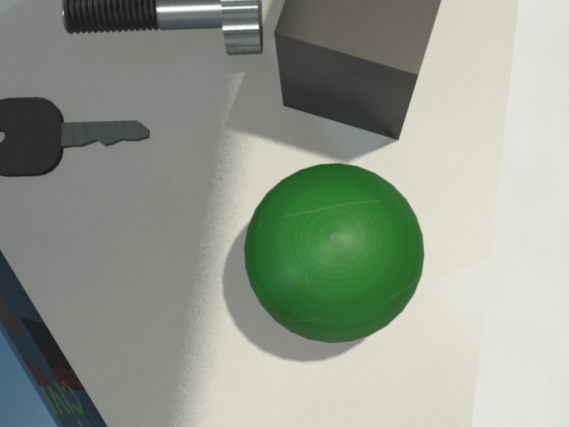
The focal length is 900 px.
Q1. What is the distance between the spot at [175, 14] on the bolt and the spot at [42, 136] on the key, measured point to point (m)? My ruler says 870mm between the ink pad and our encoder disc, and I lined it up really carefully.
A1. 0.048 metres

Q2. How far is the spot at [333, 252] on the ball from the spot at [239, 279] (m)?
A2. 0.049 metres

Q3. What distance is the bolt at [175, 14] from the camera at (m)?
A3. 0.234 metres

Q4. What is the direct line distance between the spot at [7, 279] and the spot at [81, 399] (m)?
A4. 0.035 metres

